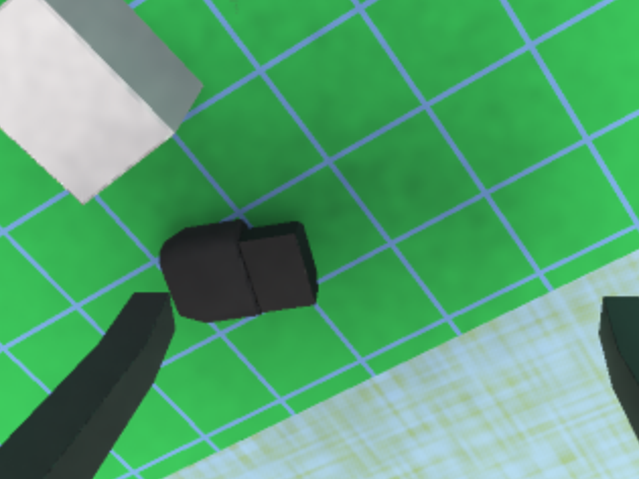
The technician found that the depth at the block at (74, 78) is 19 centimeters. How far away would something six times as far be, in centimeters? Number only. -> 114
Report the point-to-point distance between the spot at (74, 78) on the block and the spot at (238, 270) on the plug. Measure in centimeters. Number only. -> 6.7
